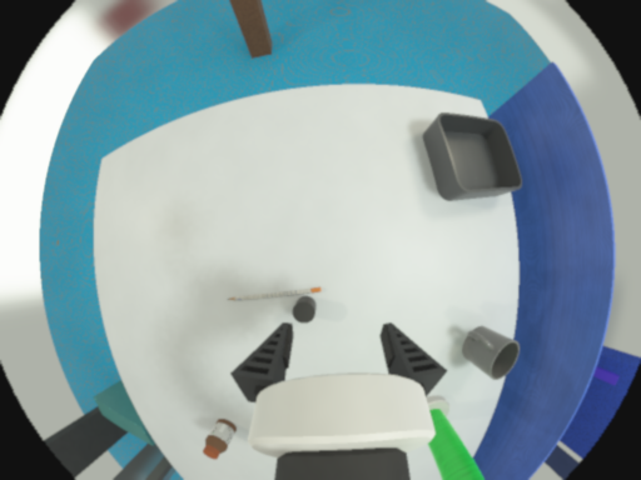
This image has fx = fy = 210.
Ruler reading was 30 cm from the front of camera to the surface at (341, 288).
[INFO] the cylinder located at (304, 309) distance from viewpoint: 26 cm
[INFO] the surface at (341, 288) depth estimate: 30 cm
